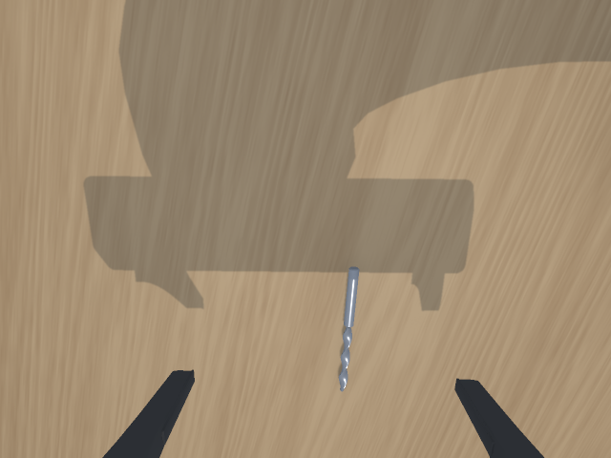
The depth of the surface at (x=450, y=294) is 16.7 centimetres.
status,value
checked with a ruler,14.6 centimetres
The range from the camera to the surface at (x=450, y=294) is 14.6 centimetres.
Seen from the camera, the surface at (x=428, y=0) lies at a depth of 11.7 centimetres.
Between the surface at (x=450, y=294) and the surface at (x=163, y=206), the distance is 11.8 centimetres.
